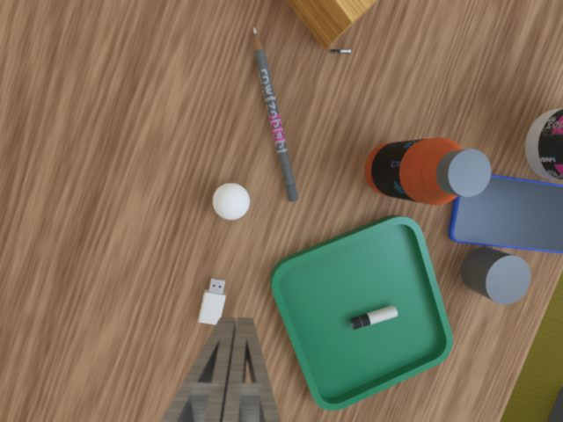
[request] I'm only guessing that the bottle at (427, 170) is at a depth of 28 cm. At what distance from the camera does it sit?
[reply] 25 cm
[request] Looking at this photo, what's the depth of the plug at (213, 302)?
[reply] 32 cm
